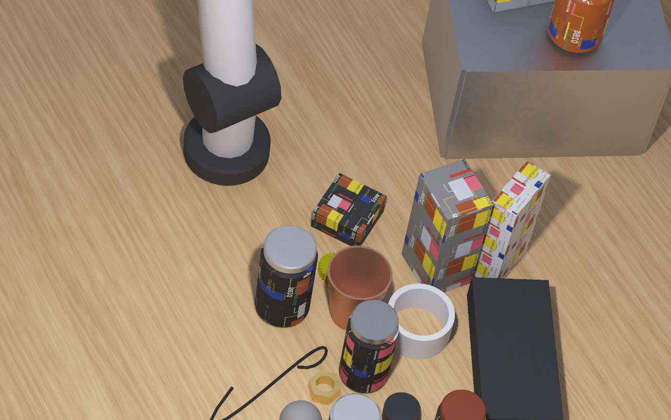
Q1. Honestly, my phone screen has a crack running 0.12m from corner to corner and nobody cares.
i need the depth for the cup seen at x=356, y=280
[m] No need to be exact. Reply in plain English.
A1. Close to 2.6m.

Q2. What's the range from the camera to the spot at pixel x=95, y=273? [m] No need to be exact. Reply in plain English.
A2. Roughly 2.6m.

